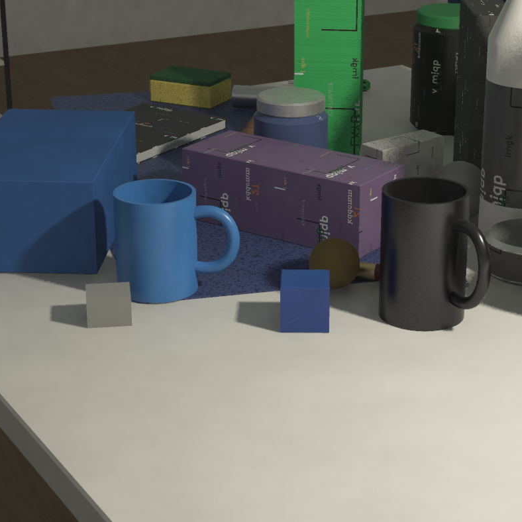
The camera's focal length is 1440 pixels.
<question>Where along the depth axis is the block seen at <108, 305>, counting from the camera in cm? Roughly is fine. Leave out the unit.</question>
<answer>113</answer>
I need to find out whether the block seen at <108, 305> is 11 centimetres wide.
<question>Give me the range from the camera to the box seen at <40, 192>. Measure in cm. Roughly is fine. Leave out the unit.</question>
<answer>121</answer>
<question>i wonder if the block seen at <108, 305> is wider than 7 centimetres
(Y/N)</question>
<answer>N</answer>
